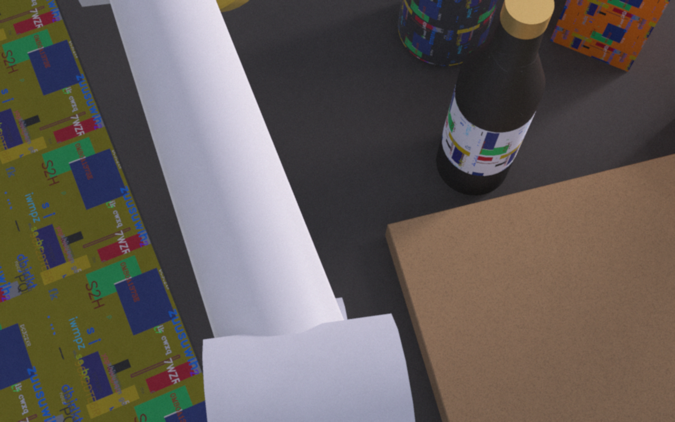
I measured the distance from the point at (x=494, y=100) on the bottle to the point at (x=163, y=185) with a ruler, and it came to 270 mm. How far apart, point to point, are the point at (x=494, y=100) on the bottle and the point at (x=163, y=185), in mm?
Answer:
270
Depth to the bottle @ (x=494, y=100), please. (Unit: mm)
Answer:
627
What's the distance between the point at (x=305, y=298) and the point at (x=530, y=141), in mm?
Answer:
471
